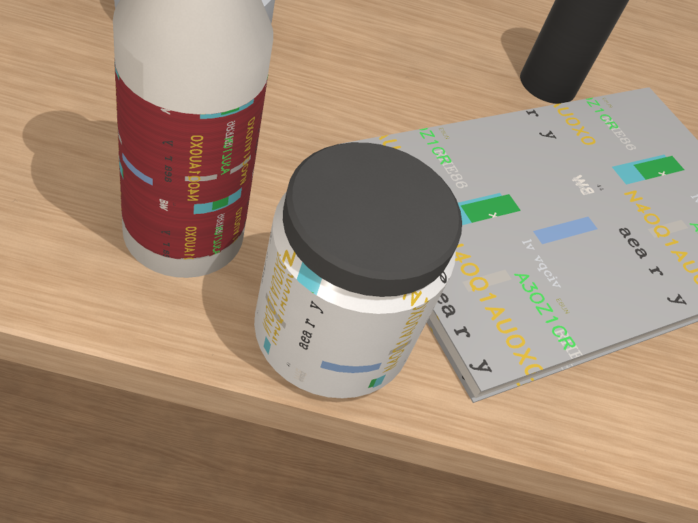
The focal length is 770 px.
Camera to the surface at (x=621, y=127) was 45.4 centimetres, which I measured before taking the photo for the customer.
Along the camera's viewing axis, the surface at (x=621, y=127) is 45.4 centimetres out.
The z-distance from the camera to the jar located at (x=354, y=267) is 25.3 centimetres.
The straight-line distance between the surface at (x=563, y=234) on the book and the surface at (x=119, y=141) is 22 centimetres.
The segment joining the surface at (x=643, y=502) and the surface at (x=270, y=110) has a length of 26.6 centimetres.
